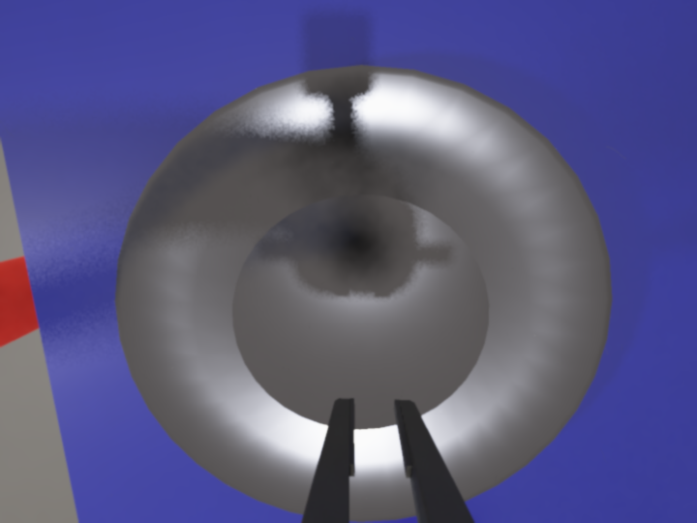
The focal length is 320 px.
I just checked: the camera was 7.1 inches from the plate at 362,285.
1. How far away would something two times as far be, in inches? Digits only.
14.2
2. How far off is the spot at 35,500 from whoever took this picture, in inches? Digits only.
41.3
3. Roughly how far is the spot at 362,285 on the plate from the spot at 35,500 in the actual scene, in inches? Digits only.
61.3
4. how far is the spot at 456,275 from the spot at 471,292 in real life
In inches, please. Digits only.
0.6
